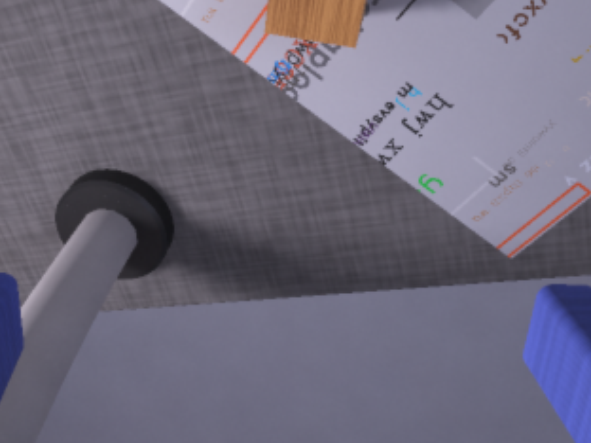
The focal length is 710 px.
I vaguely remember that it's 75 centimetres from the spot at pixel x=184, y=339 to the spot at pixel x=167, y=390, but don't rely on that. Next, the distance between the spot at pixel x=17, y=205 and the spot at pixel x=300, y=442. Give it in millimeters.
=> 1172
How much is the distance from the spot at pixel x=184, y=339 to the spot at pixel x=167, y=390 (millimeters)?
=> 168
